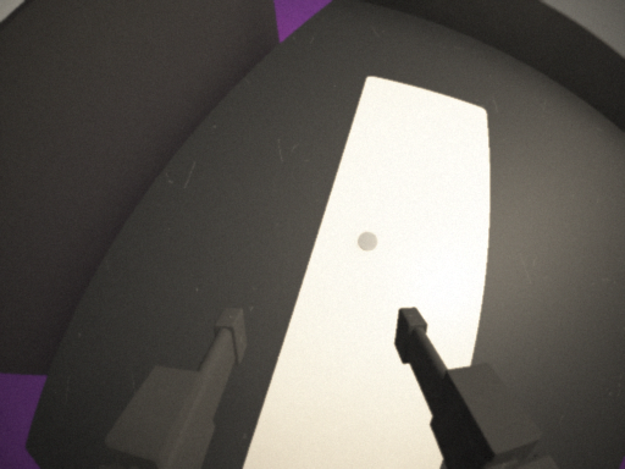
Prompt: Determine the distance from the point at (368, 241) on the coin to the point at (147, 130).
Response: ~52.3 cm

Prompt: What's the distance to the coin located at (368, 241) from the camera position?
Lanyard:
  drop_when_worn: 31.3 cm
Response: ~33.8 cm

